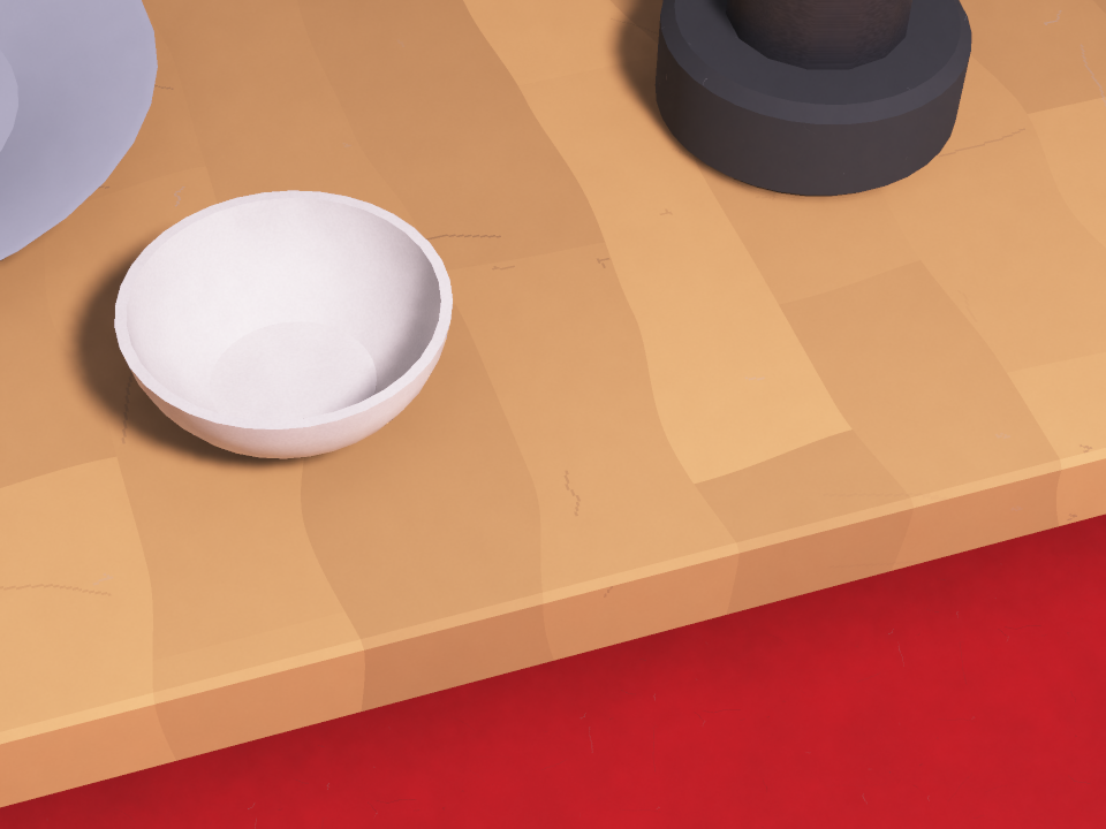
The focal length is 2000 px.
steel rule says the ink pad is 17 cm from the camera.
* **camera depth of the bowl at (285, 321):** 55.2 cm
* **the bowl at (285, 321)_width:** 8.5 cm
